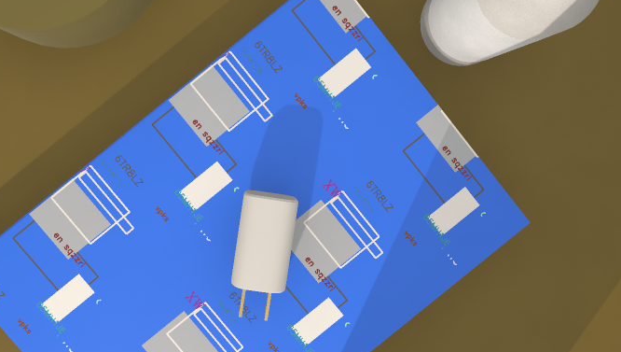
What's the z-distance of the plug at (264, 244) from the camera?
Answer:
The depth is 254 mm.
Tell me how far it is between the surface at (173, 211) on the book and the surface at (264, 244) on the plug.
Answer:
My estimate is 54 mm.
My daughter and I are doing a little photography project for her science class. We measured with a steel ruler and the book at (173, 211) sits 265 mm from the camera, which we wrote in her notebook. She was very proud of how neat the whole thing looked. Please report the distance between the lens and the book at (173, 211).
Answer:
You said it's 265 mm.
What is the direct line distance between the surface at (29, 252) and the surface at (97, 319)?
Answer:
47 mm
